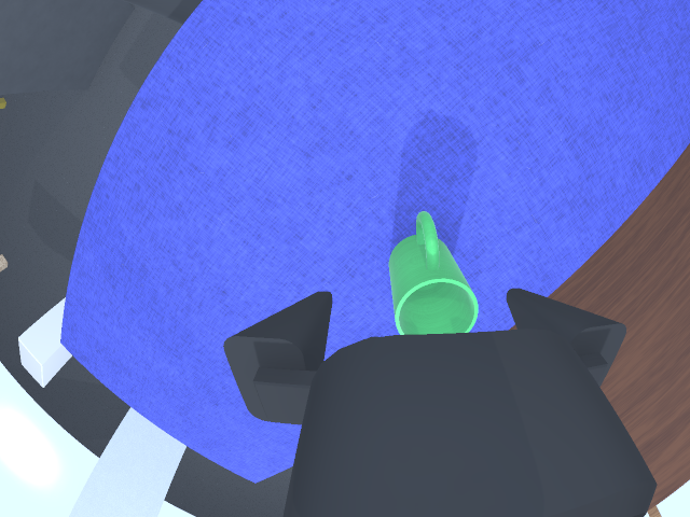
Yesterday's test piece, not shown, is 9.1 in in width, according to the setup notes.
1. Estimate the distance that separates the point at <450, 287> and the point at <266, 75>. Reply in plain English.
The direct distance between the point at <450, 287> and the point at <266, 75> works out to 10.7 in.
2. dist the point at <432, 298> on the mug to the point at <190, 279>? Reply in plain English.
From the point at <432, 298> on the mug to the point at <190, 279> it is 11 in.
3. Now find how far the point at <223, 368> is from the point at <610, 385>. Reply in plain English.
Measured point to point, the point at <610, 385> and the point at <223, 368> are 27.1 in apart.
